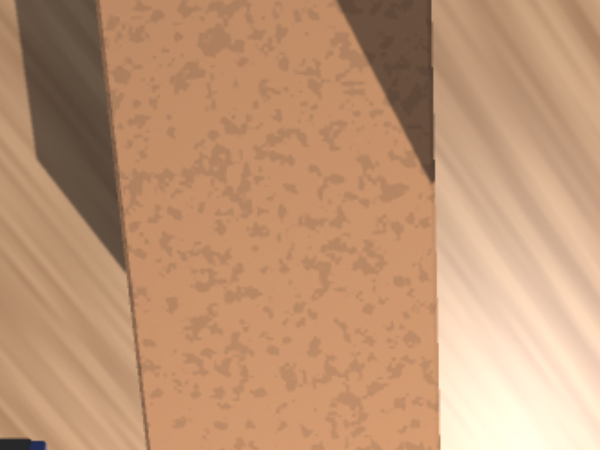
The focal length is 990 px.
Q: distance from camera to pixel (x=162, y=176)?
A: About 15.4cm.
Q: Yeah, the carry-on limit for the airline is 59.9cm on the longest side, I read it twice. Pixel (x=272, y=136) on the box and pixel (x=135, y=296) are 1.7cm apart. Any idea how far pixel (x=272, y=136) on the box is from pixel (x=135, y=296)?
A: Straight line: 1.7cm.
